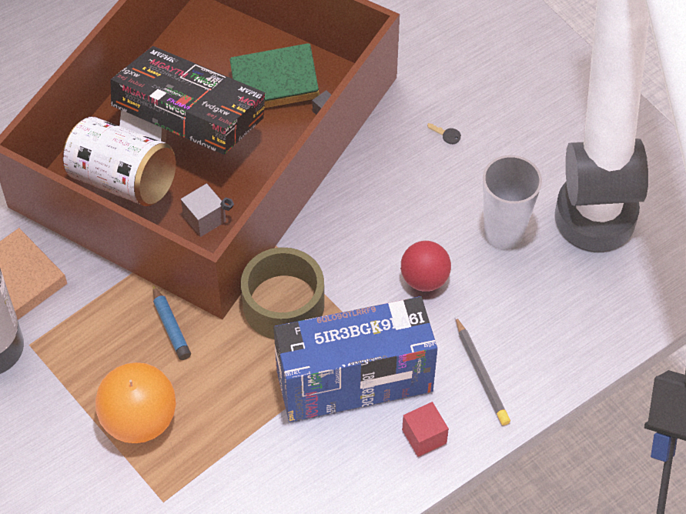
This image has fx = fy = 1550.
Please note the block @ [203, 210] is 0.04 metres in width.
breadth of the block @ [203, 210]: 0.04 metres
